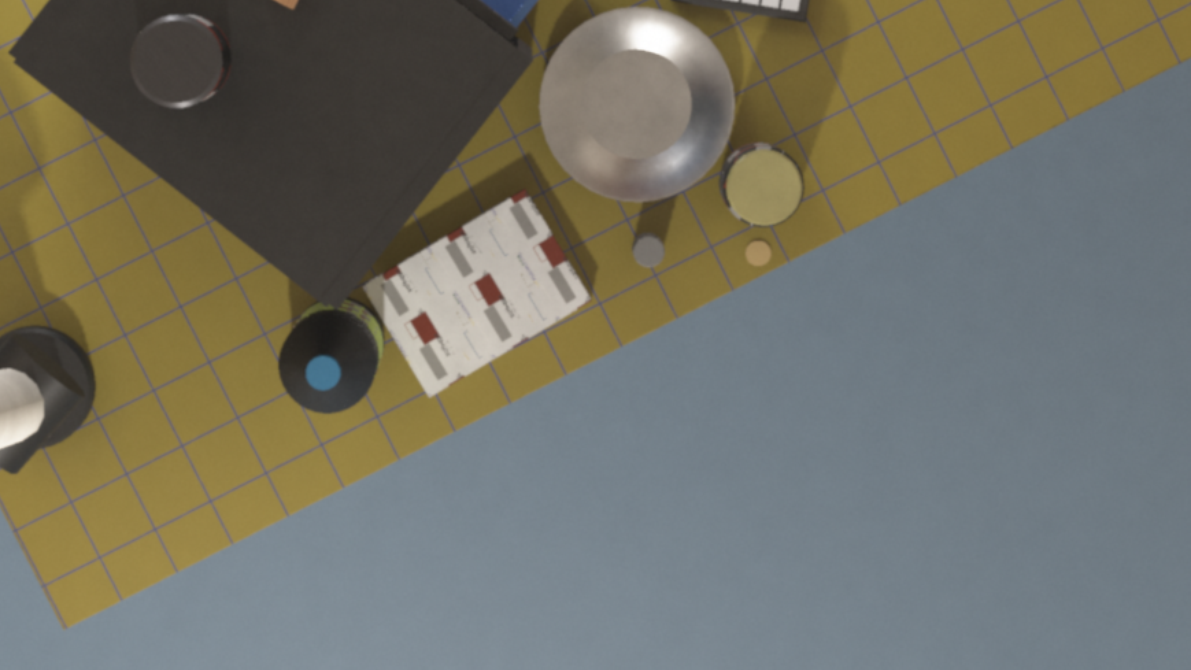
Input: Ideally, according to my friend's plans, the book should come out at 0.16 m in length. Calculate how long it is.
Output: around 0.18 m
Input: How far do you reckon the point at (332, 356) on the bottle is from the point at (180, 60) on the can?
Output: around 0.46 m
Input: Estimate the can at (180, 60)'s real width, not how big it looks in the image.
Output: around 0.08 m
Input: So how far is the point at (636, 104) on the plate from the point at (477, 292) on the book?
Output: around 0.23 m
